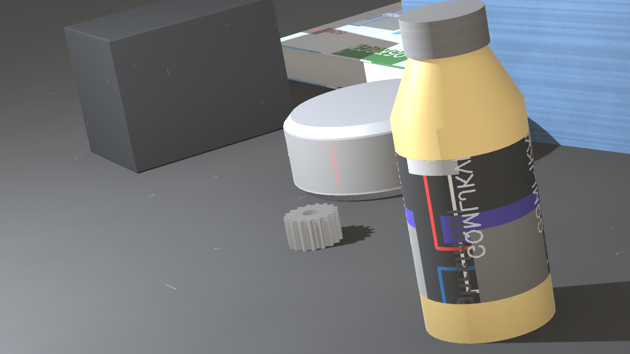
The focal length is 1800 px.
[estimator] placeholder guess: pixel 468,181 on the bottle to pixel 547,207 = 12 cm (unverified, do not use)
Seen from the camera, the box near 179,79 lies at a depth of 92.2 cm.
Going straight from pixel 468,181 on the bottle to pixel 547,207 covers 15.2 cm.
